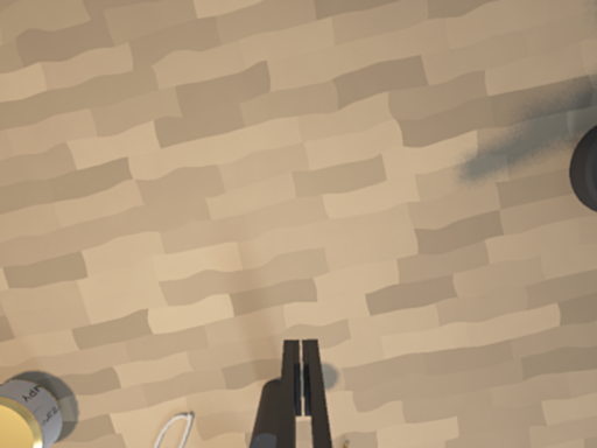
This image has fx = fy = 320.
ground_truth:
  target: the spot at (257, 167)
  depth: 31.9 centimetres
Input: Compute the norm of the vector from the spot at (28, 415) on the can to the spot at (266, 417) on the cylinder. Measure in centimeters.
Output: around 25.2 centimetres
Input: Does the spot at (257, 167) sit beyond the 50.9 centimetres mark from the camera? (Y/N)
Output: N
